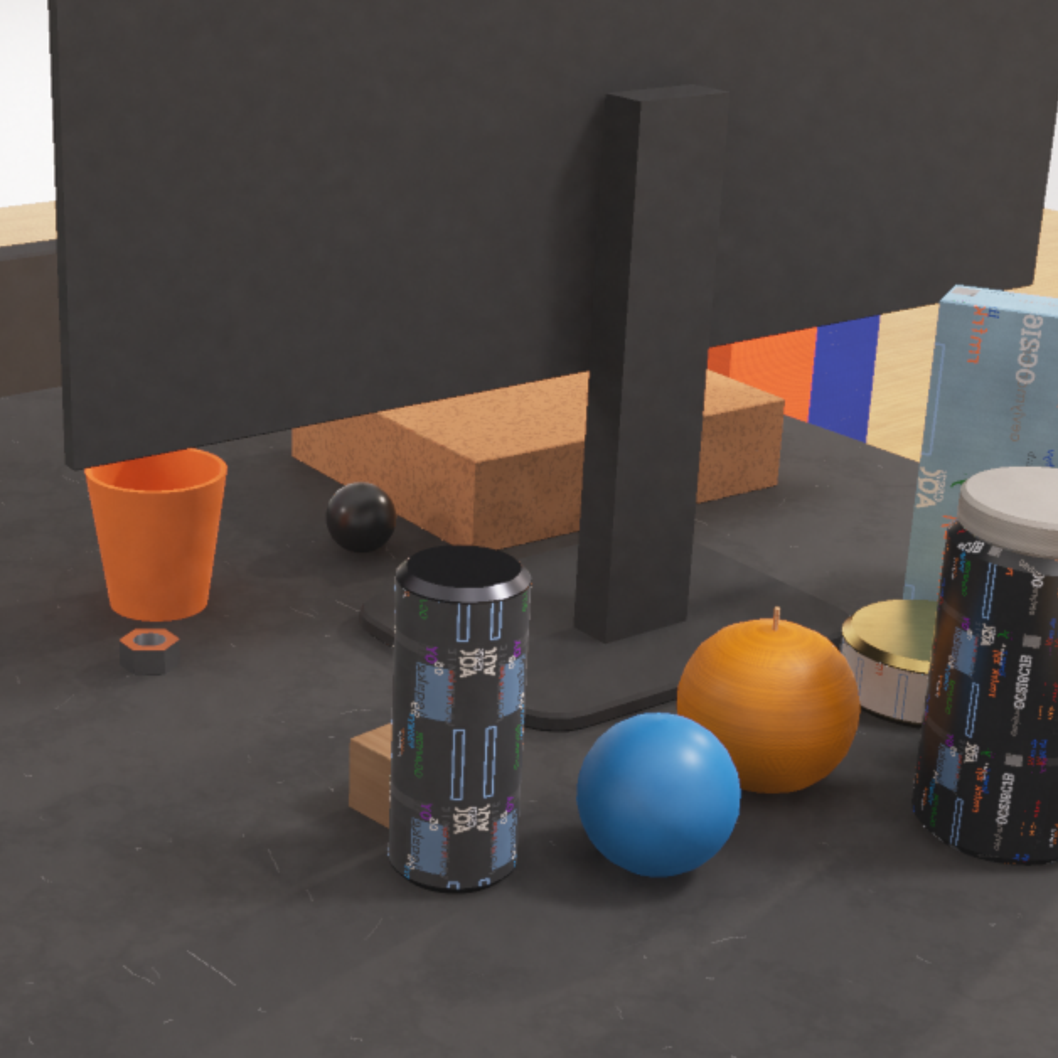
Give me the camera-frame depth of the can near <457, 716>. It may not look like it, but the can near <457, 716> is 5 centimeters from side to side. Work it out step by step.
Actual size ≈ 5.0 cm, as given
Edge pixels: (393, 717), (523, 721)
Size in pixels = √((523 − 393)² + (721 − 717)²) = 130 px
Focal length ≈ 2130 px
Depth = focal length × actual size ÷ size in pixels = 2130 × 5.0 ÷ 130 = 81.9 cm
